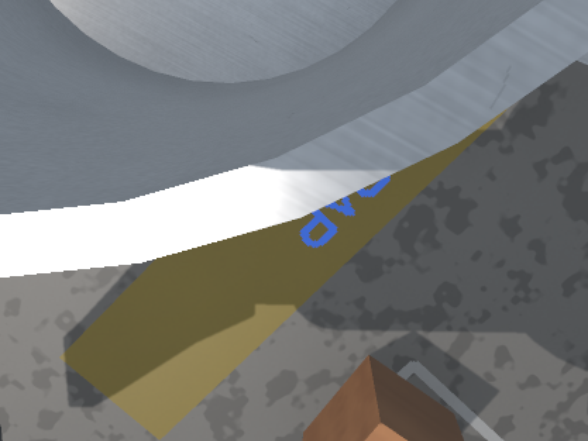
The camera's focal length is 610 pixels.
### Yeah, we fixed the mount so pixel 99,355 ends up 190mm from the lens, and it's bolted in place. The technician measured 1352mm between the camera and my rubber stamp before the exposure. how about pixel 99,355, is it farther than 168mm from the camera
Yes.

